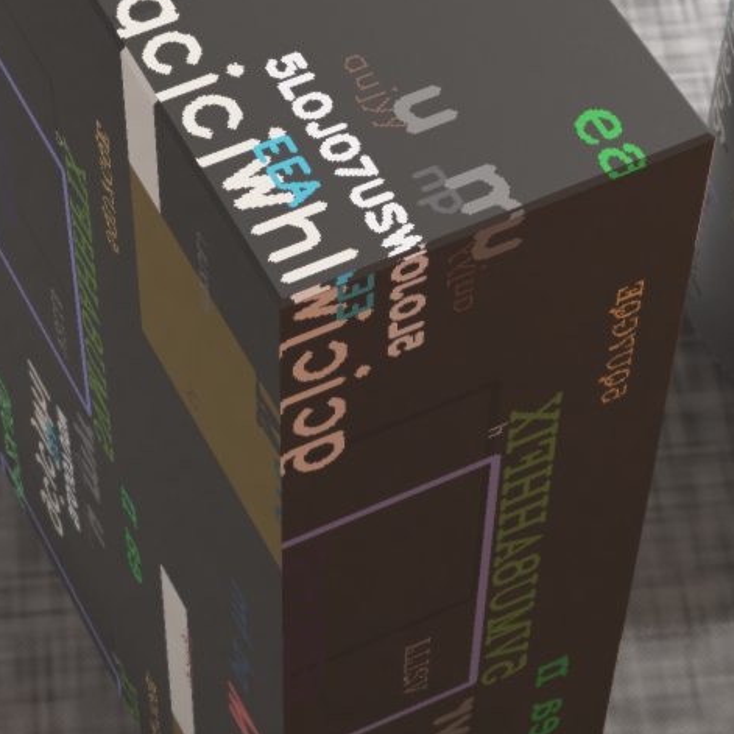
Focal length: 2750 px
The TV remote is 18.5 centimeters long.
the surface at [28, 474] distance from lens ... 54.7 centimeters
